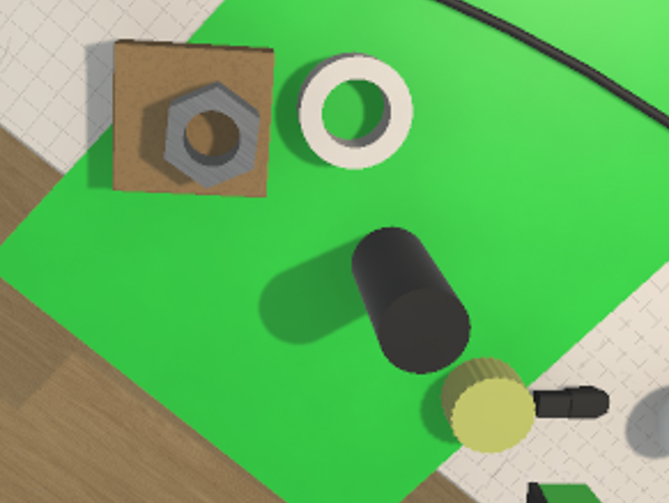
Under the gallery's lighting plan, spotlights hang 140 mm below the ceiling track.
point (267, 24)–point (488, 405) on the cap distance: 221 mm
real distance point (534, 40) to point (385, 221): 112 mm
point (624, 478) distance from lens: 490 mm
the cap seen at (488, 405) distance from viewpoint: 435 mm
